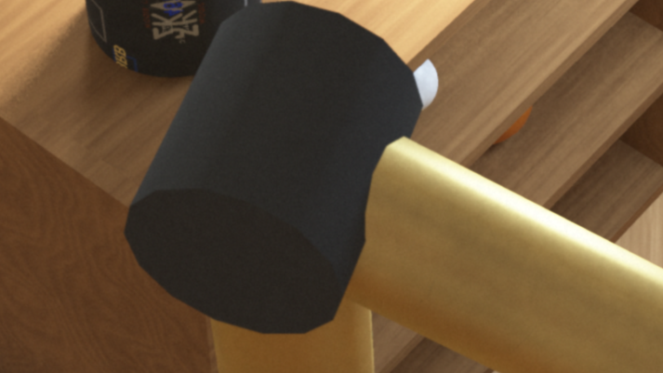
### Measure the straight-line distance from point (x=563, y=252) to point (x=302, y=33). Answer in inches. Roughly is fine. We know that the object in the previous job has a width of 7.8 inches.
5 inches

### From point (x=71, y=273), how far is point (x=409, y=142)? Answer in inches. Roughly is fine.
15 inches

